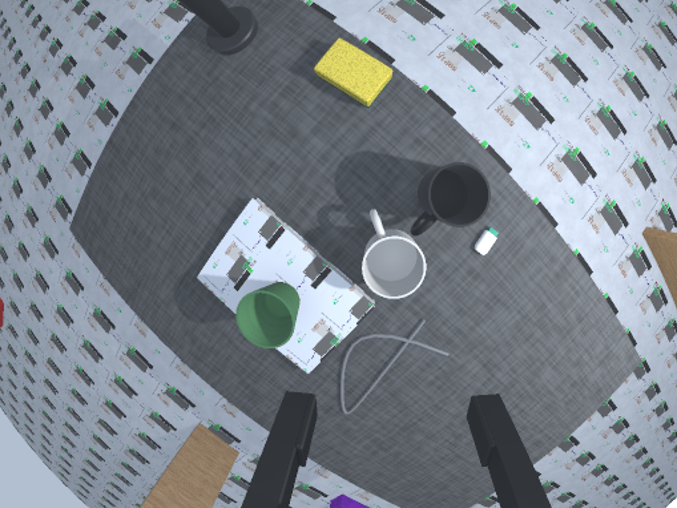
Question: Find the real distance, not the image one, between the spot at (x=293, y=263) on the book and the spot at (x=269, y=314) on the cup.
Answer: 87 millimetres

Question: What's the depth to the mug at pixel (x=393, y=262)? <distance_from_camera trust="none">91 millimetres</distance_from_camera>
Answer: 471 millimetres

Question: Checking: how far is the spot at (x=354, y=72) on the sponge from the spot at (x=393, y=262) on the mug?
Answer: 283 millimetres

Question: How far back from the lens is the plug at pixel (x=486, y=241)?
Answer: 442 millimetres

